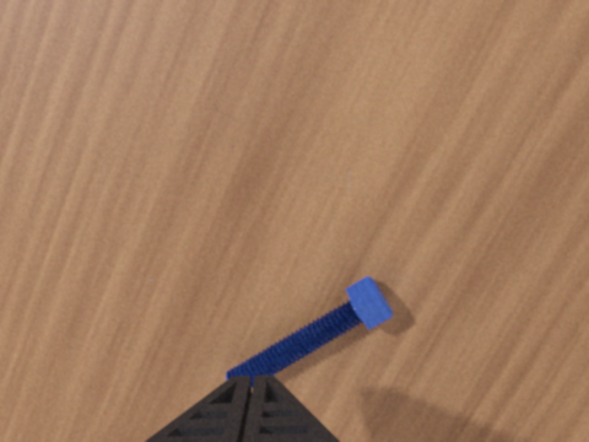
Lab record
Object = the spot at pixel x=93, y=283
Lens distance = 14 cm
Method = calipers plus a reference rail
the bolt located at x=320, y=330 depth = 13.4 cm
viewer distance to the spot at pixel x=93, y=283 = 14 cm
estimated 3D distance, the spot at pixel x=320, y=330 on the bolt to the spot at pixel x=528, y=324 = 6.1 cm
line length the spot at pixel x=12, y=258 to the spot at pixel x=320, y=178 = 8.7 cm
